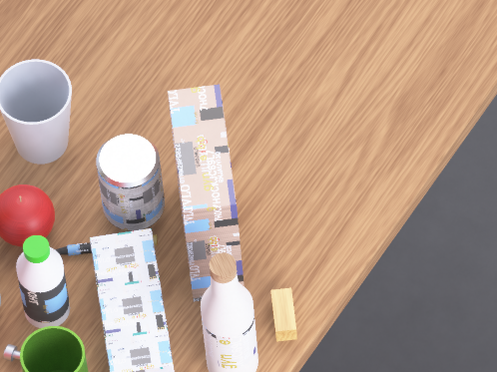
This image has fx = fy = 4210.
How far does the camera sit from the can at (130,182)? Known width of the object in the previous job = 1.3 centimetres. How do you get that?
Physical span ≈ 7.1 cm
Opposite edges: (100, 186), (160, 177)
Apparent span = √((160 − 100)² + (186 − 177)²) = 61 px
Depth = focal length × physical span / apparent span = 4210 × 7.1 / 61 = 490.0 cm
